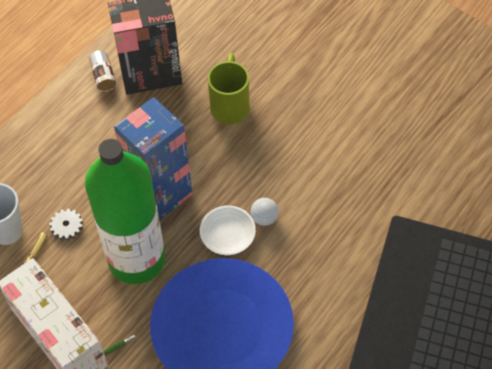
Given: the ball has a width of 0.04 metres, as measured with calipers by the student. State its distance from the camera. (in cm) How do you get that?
Real span ≈ 4.0 cm (as stated)
Edges: (255, 220), (274, 202)
Span in pixels = √((274 − 255)² + (220 − 202)²) = 26 px
Focal length ≈ 1050 px
Distance from the camera = focal length × real span ÷ span in pixels = 1050 × 4.0 ÷ 26 = 161.5 cm
